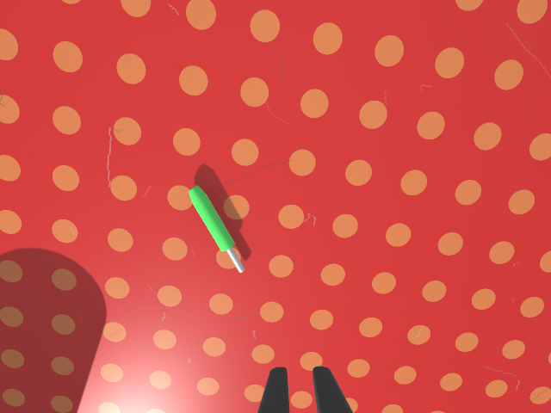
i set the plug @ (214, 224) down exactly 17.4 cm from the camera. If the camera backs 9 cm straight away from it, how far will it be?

26.4 cm

